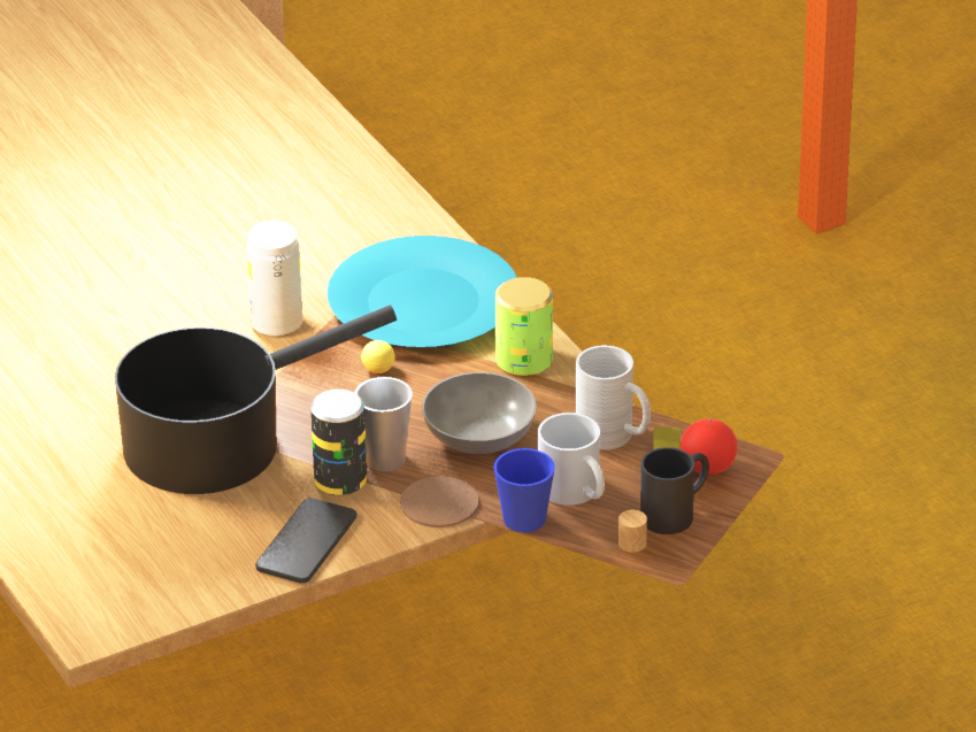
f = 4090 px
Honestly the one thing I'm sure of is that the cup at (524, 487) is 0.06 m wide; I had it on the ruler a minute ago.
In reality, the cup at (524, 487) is 0.06 m wide.
